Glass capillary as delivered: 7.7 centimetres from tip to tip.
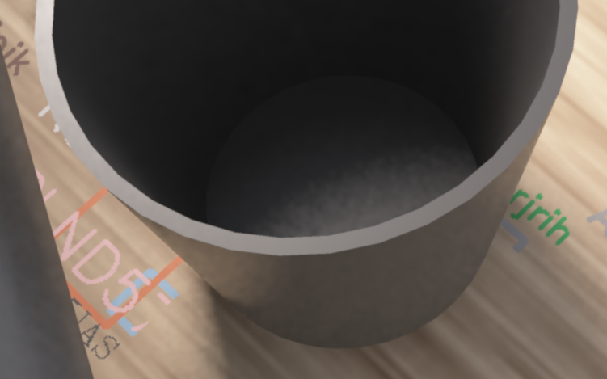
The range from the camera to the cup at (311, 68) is 37.5 centimetres.
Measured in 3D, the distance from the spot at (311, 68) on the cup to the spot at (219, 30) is 3 centimetres.
